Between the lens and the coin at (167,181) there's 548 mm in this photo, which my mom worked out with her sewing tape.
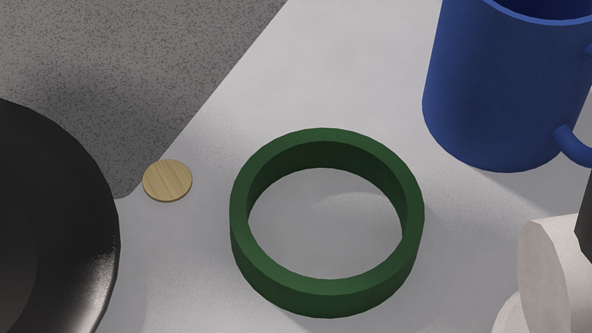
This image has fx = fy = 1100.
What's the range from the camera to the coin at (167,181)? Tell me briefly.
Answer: Depth: 548 mm.
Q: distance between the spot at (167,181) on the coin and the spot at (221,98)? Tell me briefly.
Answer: Straight line: 59 mm.
